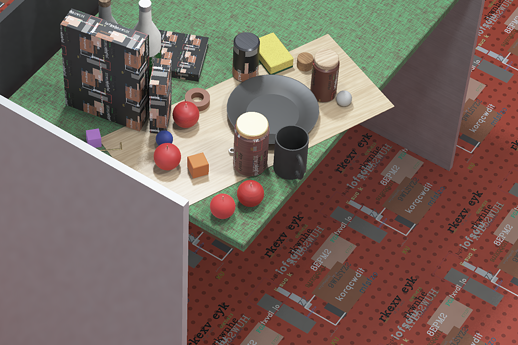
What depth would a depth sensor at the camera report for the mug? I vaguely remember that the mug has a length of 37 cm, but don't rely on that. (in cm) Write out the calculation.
Actual span ≈ 13.2 cm
Edge pixels: (288, 179), (293, 125)
Span in pixels = √((293 − 288)² + (179 − 125)²) = 54 px
Focal length ≈ 1760 px
Depth = focal length × actual span / span in pixels = 1760 × 13.2 / 54 = 430.2 cm
